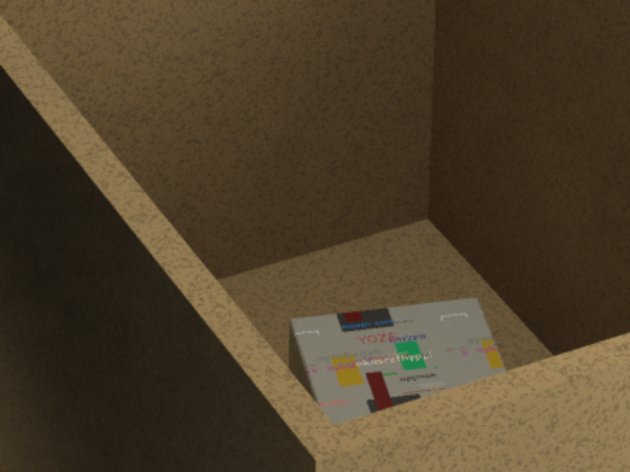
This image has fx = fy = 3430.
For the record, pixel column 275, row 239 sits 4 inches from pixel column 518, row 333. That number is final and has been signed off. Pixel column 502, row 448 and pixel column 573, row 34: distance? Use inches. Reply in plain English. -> I get 10.4 inches.
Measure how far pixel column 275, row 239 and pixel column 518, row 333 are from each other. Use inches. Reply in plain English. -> It comes to 4 inches.
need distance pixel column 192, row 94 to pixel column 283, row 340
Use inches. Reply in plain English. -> 3.9 inches
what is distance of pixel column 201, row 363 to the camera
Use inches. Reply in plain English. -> 39 inches from the camera.
